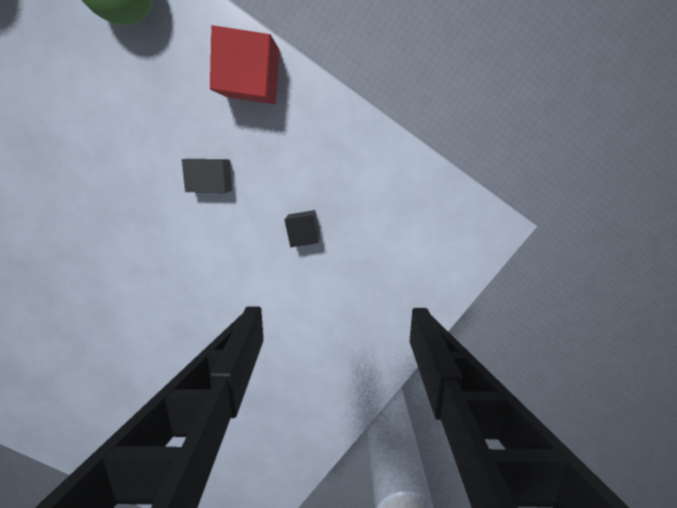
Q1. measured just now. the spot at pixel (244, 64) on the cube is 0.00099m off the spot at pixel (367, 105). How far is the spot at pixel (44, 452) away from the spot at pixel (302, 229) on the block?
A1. Approximately 0.535m.

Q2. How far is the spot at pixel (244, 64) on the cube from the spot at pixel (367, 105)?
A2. It looks closer to 0.134m, so I'd double-check that 0.00099m.

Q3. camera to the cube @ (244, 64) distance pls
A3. I'd estimate 0.321m.

